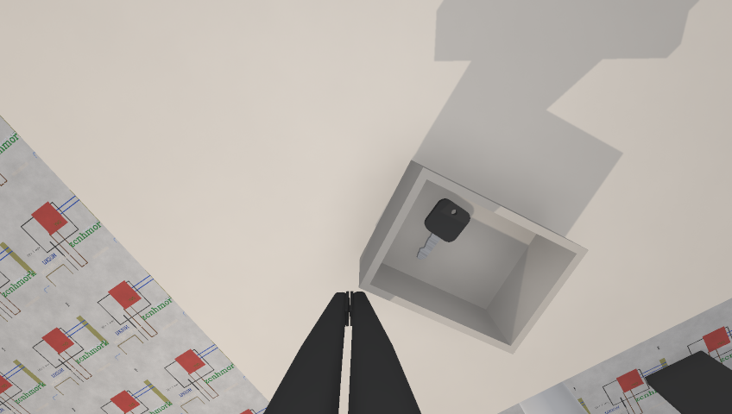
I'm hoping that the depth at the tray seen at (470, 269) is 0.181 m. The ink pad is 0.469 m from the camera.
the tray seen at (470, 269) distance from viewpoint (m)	0.209
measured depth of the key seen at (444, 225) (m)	0.197
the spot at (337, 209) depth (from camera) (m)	0.201
